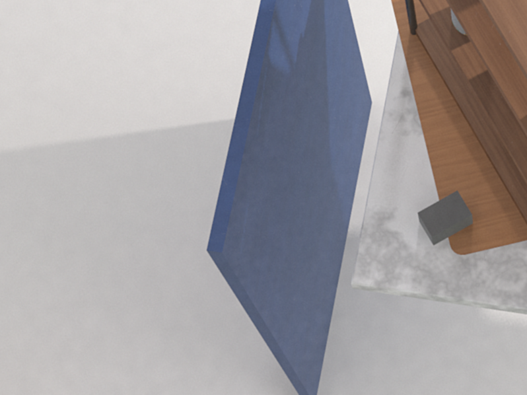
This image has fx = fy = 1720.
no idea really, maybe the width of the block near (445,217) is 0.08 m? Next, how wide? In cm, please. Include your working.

Distance: about 218.9 cm
Edges: (424, 229), (466, 206)
Size in pixels = sqrt((466 - 424)^2 + (229 - 206)^2) = 48 px
Physical size = distance * size in pixels / focal length = 218.9 * 48 / 1720 = 6.1 cm
